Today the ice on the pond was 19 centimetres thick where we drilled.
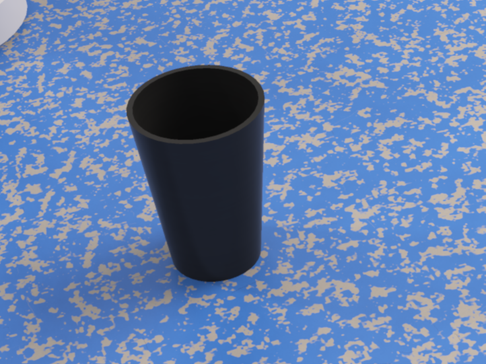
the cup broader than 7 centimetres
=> No.
